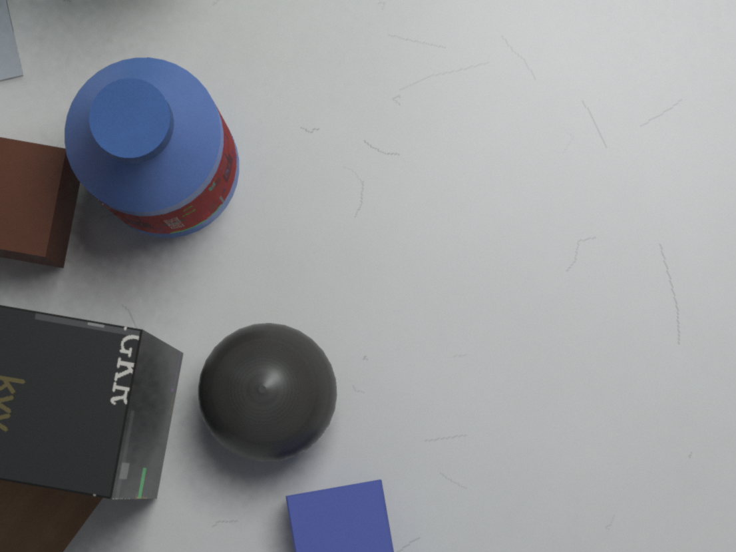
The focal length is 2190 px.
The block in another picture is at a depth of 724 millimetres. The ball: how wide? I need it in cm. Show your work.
Depth ≈ 88.5 cm
Opposite edges: (199, 382), (335, 402)
Size in pixels = √((335 - 199)² + (402 - 382)²) = 137 px
Actual size = depth × size in pixels / focal length = 88.5 × 137 / 2190 = 5.5 cm
